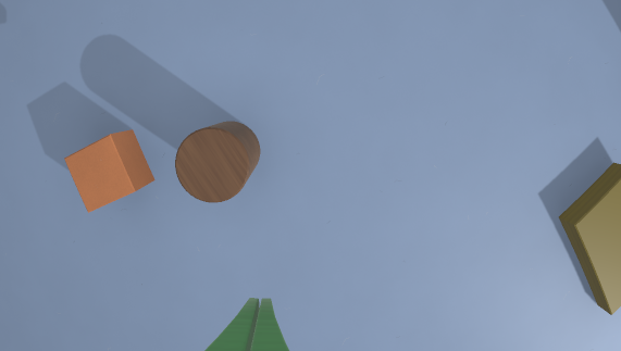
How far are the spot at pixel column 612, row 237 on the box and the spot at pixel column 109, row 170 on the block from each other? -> approx. 30.8 cm
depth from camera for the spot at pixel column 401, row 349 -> approx. 25.4 cm
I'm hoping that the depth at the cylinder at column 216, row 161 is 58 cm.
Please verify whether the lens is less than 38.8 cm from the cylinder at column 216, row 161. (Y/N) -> Y
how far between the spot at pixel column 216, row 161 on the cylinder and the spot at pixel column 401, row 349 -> approx. 17.6 cm
